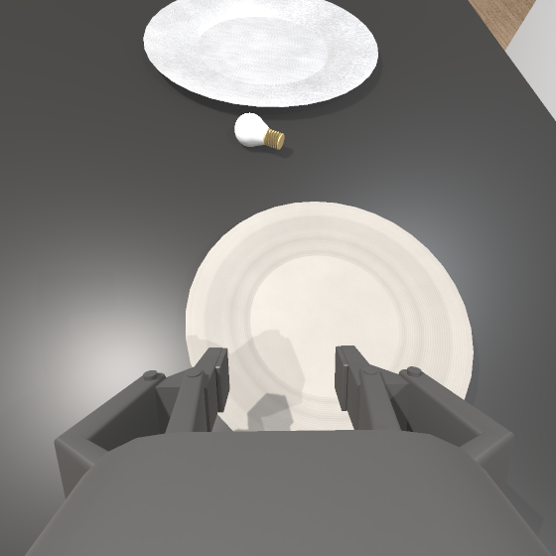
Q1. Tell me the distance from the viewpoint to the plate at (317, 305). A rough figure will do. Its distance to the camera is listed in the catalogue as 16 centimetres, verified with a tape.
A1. 16 centimetres

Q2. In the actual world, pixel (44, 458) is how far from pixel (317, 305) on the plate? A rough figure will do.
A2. Approximately 13 centimetres

